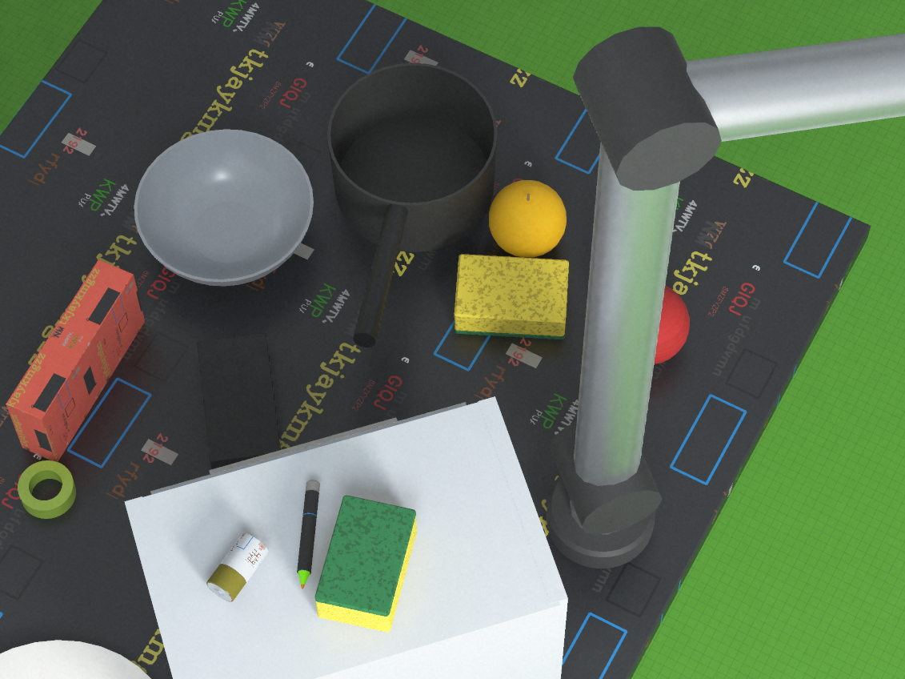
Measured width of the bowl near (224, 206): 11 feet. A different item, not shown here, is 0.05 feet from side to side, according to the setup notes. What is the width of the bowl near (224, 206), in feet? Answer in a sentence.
About 0.6 feet, going by the photo. Is 11 feet a typo?
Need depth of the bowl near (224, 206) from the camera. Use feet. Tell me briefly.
8.1 feet, roughly.
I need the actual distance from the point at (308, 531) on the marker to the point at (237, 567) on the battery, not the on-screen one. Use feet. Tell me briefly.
Roughly 0.2 feet.
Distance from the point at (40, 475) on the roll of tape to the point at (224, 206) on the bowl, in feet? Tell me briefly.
Around 1.1 feet, point to point.
